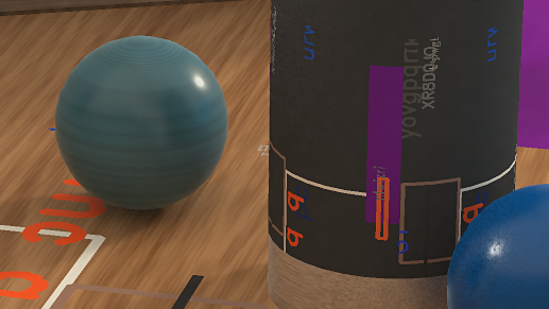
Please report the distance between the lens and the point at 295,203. 627 mm, roughly.
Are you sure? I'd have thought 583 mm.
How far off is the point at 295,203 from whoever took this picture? That's 627 mm.
